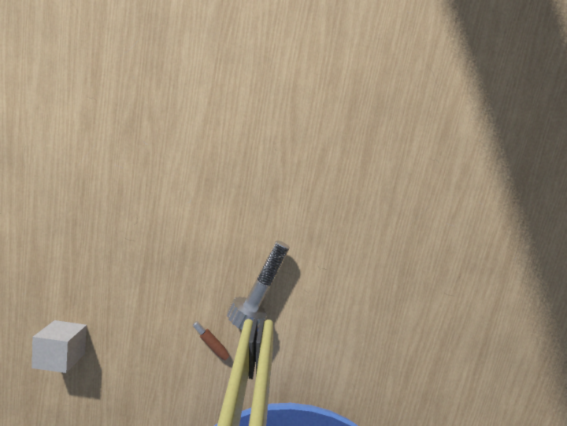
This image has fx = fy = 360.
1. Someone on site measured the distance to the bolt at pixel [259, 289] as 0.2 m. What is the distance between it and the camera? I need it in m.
It's 0.2 m.
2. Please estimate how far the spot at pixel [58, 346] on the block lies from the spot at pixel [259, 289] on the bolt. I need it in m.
Straight line: 0.12 m.
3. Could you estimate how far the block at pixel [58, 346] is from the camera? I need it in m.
It's 0.2 m away.
